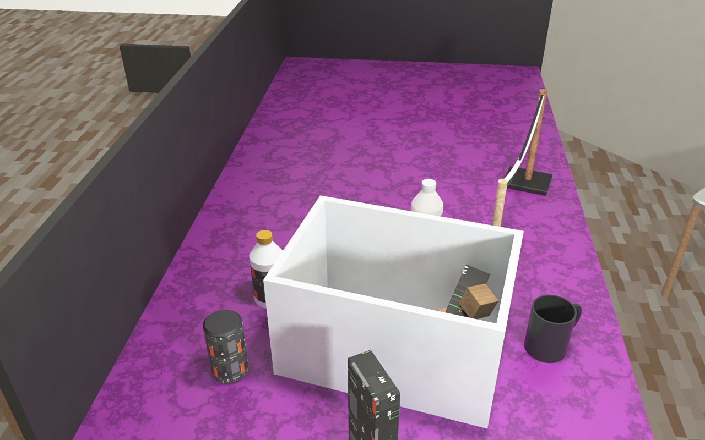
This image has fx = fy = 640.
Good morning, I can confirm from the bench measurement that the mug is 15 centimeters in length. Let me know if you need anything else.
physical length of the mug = 15 centimeters
